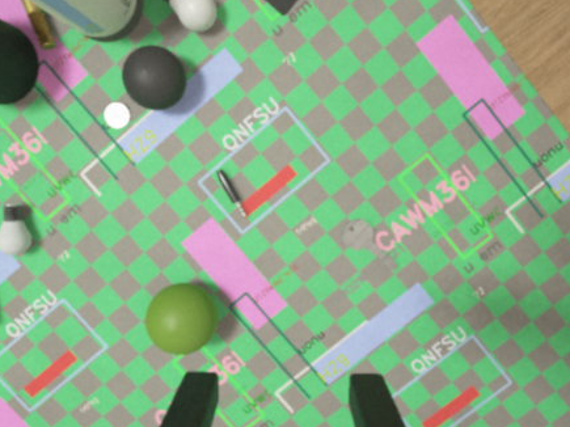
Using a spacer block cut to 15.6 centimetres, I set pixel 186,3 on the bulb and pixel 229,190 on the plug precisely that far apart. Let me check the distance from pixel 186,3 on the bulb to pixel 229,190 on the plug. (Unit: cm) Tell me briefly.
15.6 centimetres
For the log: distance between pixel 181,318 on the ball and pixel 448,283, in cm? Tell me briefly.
I get 24.5 centimetres.
